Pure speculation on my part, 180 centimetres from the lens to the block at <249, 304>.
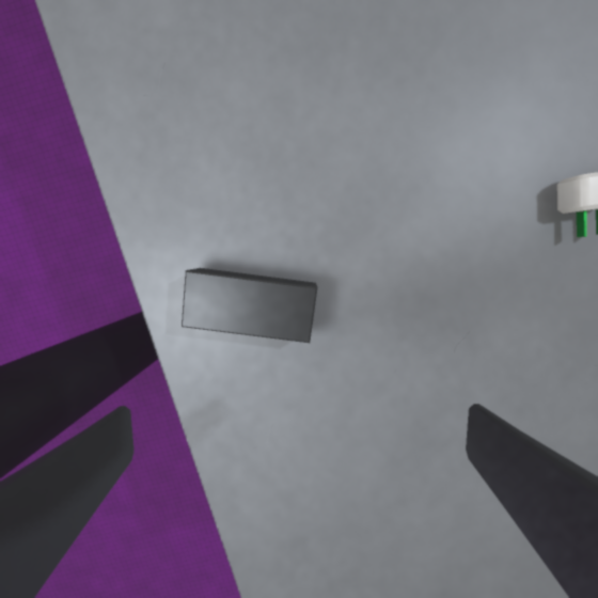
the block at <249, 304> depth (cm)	20.5
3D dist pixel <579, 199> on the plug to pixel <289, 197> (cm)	18.4
